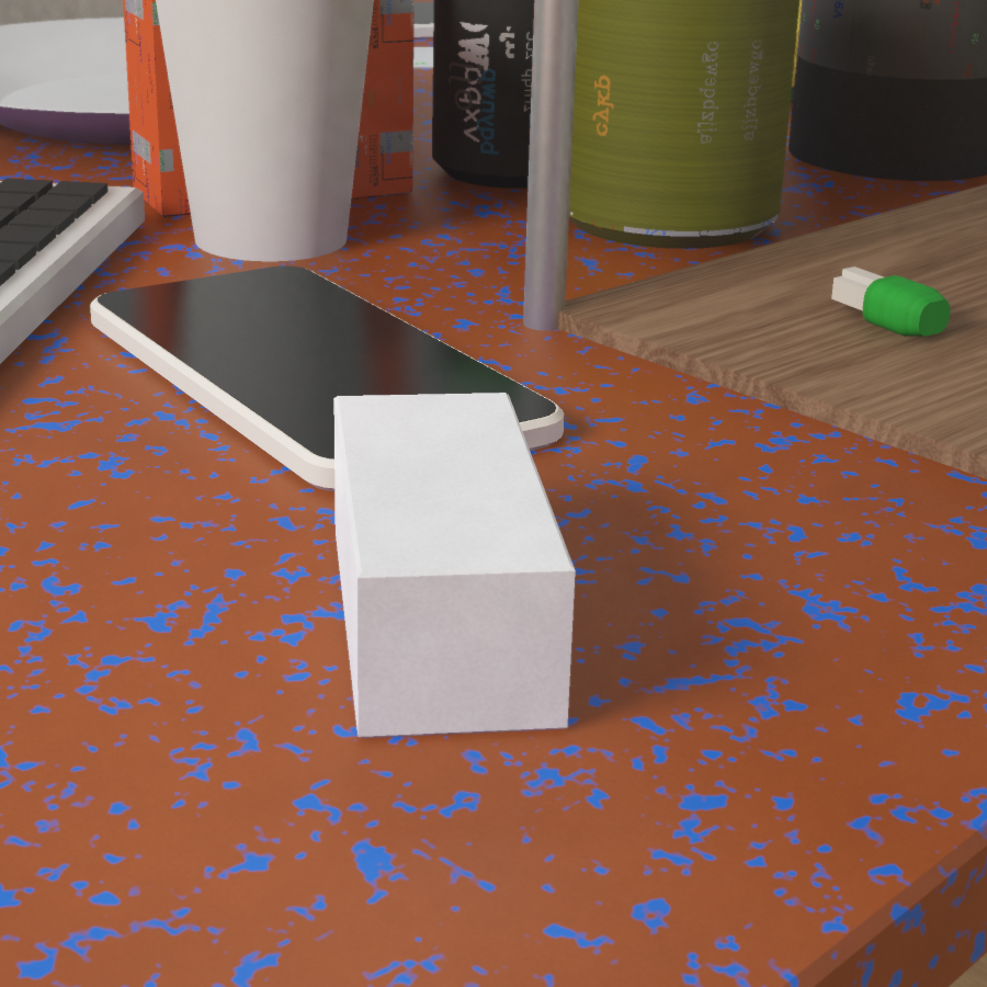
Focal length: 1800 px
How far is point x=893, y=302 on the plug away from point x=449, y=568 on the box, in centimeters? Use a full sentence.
The direct distance between point x=893, y=302 on the plug and point x=449, y=568 on the box works out to 24.7 centimeters.
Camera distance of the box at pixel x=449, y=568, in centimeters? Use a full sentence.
The camera is separated from the box at pixel x=449, y=568 by 31 centimeters.
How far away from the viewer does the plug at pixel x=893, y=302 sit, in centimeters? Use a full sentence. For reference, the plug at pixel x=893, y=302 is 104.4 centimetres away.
Relative to the camera, the plug at pixel x=893, y=302 sits at a depth of 104.4 centimeters.
